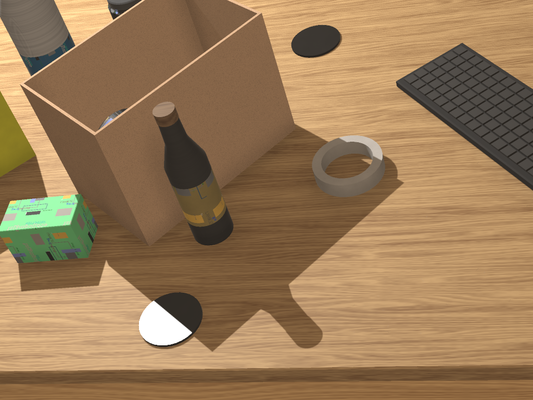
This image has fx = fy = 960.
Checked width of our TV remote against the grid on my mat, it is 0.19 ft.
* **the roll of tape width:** 0.3 ft
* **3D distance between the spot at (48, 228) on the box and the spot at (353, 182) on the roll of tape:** 1.4 ft
